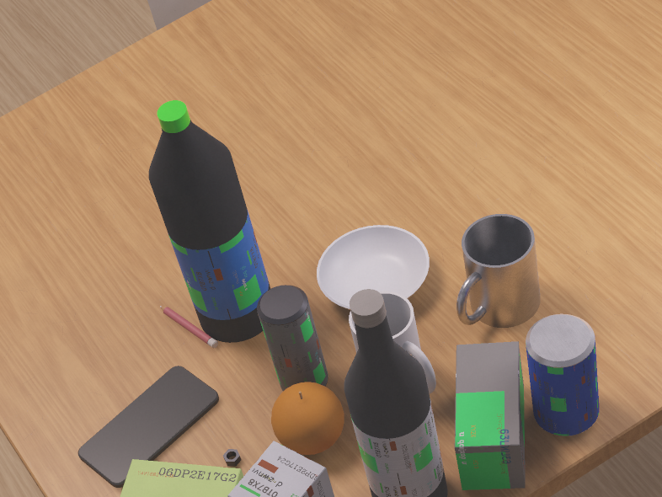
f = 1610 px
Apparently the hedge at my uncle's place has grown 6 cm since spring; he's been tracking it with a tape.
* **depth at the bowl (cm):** 183
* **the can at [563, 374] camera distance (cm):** 155
